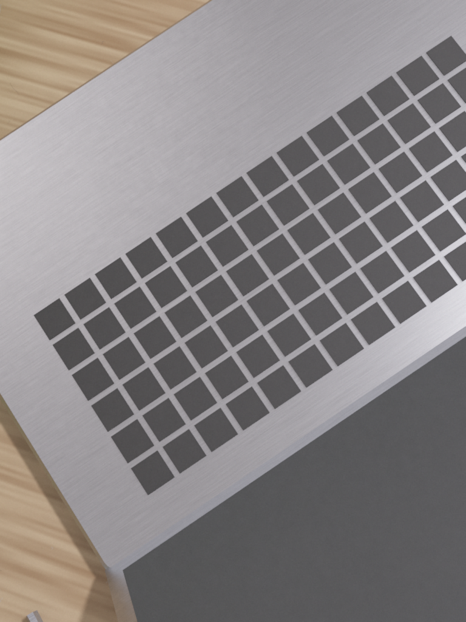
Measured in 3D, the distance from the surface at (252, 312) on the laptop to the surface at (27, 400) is 5 in.
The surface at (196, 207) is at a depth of 24 in.
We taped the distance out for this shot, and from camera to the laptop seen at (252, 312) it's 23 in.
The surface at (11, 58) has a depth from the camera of 25 in.
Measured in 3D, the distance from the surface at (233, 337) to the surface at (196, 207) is 3 in.
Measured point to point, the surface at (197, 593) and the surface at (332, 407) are 5 in apart.
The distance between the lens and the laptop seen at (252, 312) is 23 in.
